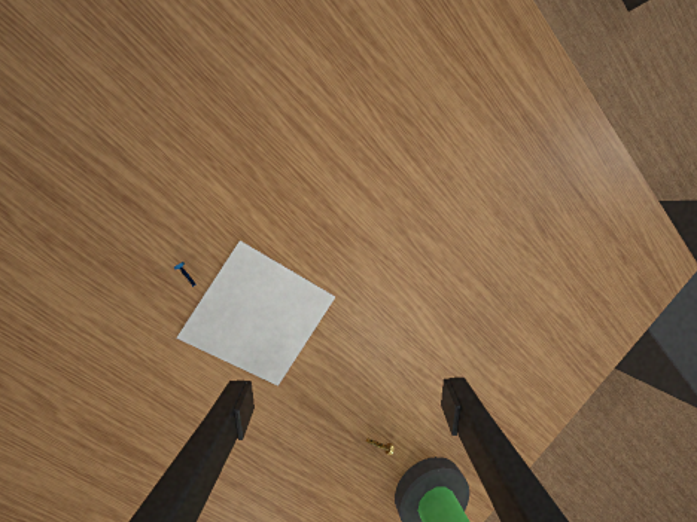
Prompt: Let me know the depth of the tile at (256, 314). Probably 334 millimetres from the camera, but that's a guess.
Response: I'd say 310 millimetres.

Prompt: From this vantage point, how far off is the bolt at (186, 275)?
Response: Looks like 288 millimetres.

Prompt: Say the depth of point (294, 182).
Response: 299 millimetres from the camera.

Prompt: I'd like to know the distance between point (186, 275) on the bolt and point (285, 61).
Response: About 212 millimetres apart.

